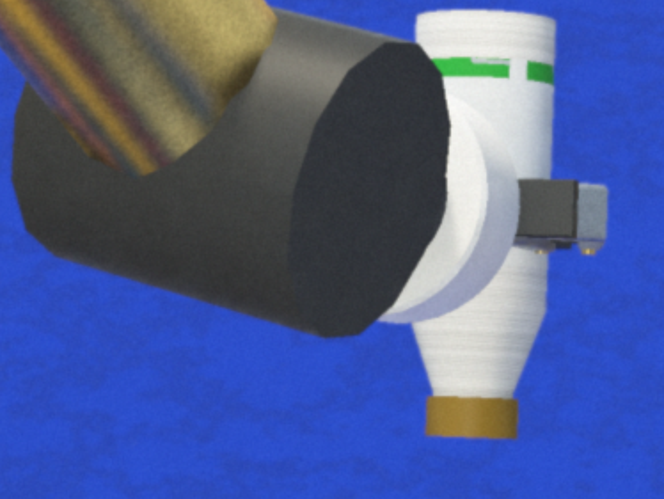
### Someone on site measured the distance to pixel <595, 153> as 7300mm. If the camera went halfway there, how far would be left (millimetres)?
3650

